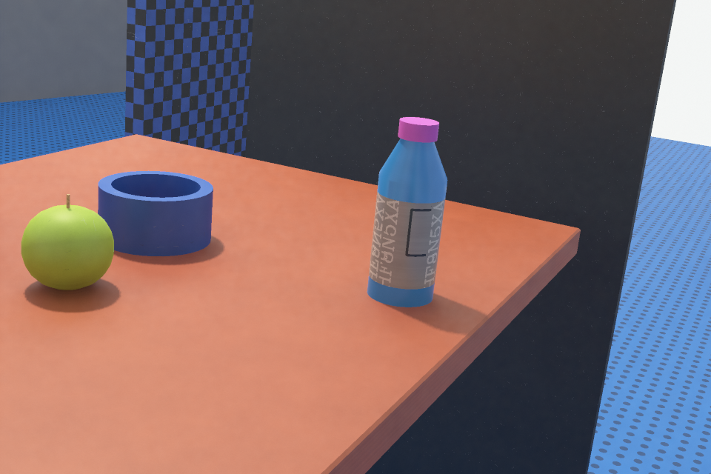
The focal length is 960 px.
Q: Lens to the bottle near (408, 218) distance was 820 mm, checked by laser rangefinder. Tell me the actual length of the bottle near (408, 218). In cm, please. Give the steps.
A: Distance from the camera = 82.0 cm (given)
Endpoints: (398, 306), (419, 118)
Span in pixels = √((419 − 398)² + (306 − 118)²) = 189 px
Real span = distance from the camera × span in pixels ÷ focal length = 82.0 × 189 ÷ 960 = 16.1 cm
